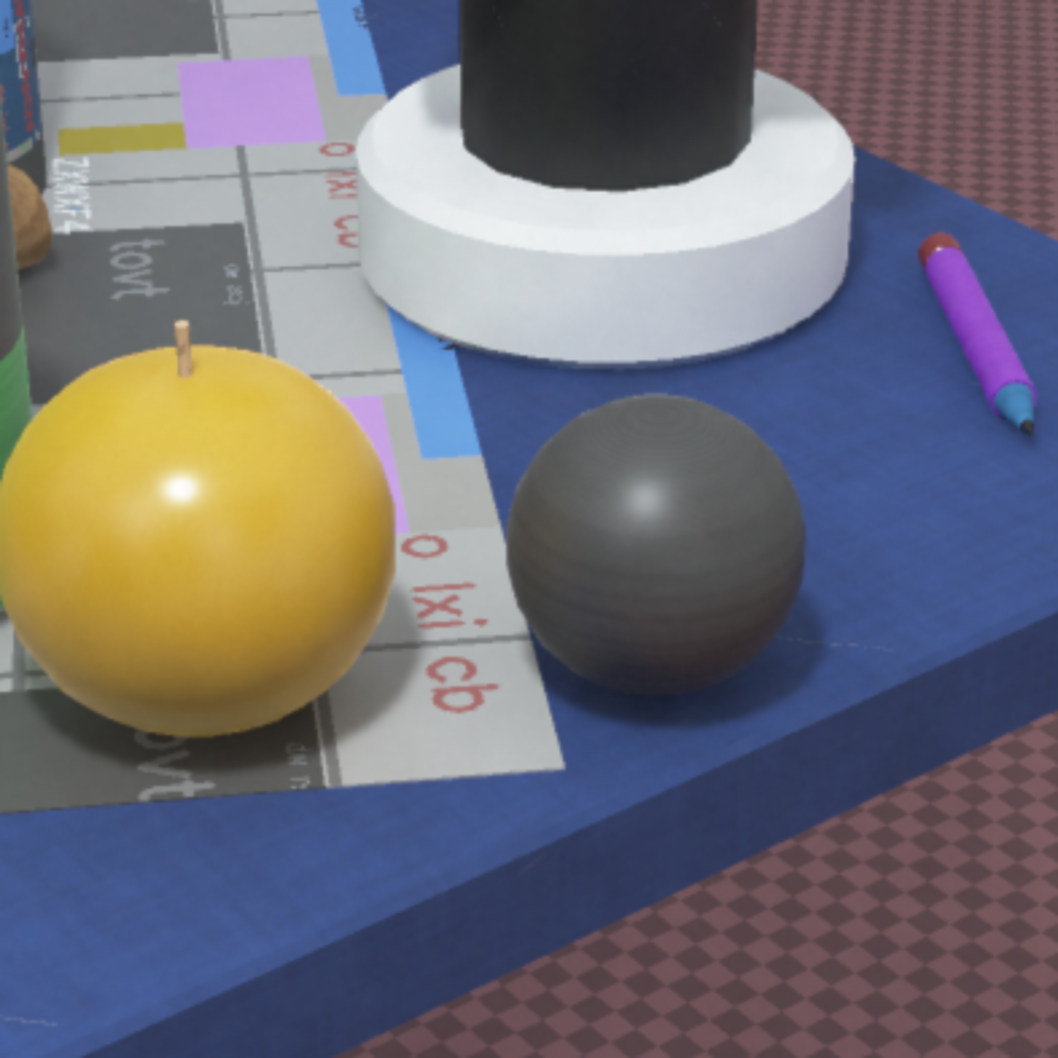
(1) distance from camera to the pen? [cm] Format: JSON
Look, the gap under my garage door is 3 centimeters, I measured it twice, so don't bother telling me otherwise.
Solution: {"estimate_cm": 67}
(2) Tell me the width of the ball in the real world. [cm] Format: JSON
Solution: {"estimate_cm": 5}
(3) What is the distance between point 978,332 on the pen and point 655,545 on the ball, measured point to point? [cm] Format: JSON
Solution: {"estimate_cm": 18}
